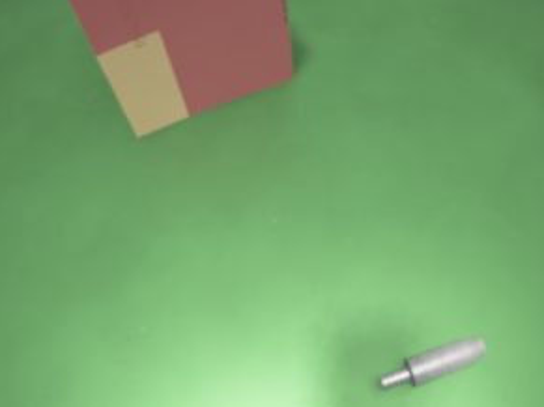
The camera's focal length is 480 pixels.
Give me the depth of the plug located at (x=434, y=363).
The depth is 5.7 in.

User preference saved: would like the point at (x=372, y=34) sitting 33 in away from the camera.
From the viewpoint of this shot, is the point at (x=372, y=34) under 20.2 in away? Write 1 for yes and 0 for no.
1

